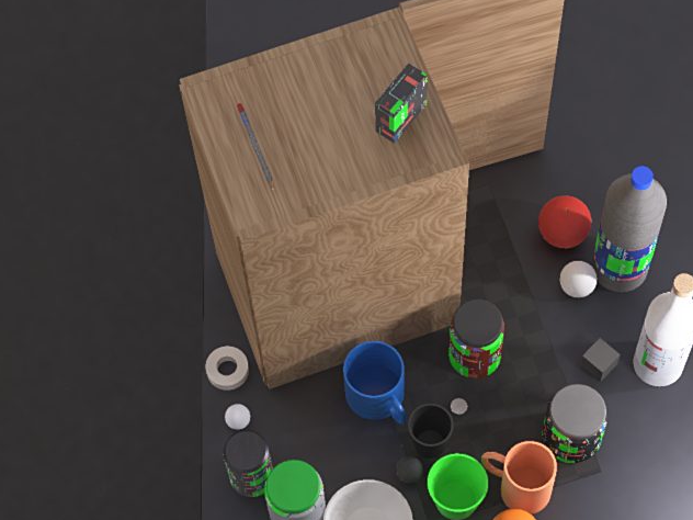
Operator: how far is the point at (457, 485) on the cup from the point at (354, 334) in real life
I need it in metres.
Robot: 0.27 meters
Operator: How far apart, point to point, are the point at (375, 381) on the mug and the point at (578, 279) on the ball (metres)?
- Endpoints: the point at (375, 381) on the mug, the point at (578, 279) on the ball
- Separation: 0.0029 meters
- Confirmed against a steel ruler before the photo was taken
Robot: It looks closer to 0.35 meters, so I'd double-check that 0.0029 meters.
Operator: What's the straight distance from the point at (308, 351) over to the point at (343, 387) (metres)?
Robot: 0.11 meters
